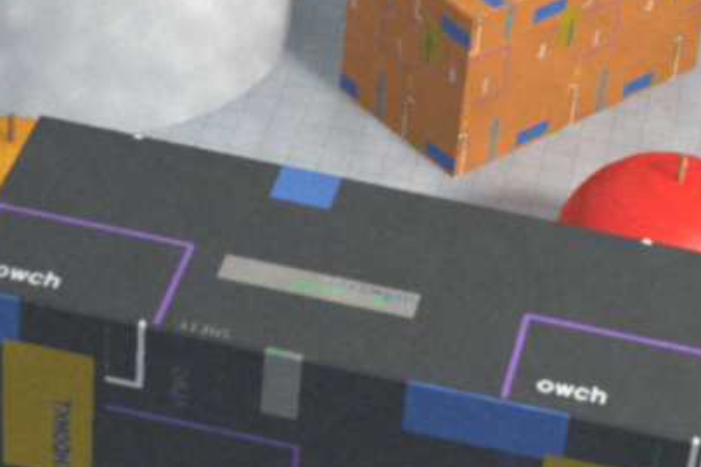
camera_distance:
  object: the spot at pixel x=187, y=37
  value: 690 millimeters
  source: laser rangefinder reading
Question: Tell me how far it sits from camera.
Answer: 690 millimeters

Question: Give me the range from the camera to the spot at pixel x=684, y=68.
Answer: 741 millimeters

